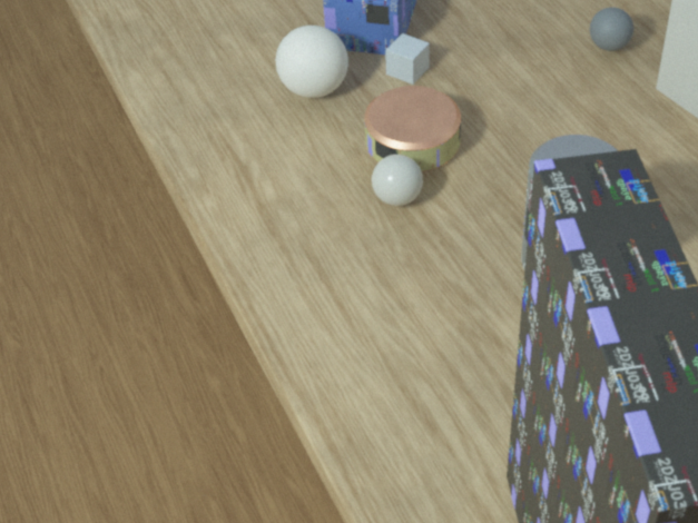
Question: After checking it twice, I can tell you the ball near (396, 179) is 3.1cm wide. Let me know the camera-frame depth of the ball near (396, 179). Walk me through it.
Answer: Actual span ≈ 3.1 cm, as given
Opposite edges: (372, 180), (422, 180)
Span in the image = 422 - 372 = 50 px
Focal length ≈ 1100 px
Depth = focal length × actual span / span in the image = 1100 × 3.1 / 50 = 68.2 cm
